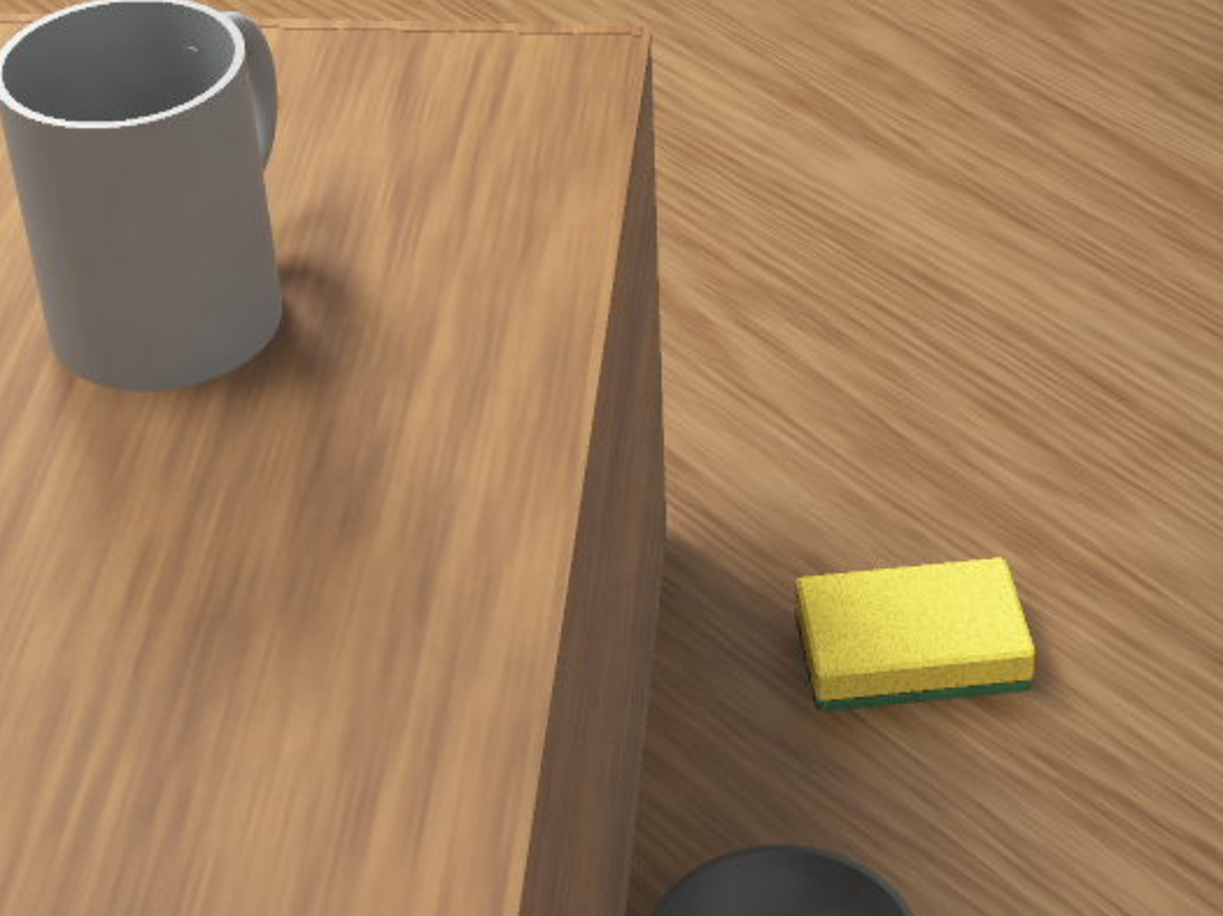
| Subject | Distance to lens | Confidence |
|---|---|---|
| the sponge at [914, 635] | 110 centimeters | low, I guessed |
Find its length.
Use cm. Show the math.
Depth ≈ 109.4 cm
Endpoints: (802, 645), (1024, 623)
Span in pixels = √((1024 - 802)² + (645 - 623)²) = 223 px
Focal length ≈ 2530 px
True span = depth · span in pixels / focal length = 109.4 · 223 / 2530 = 9.6 cm
